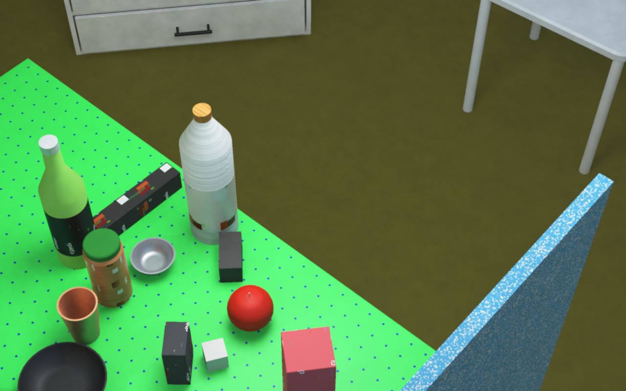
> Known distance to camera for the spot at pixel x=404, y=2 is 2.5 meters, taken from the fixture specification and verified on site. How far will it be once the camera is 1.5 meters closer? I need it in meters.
1
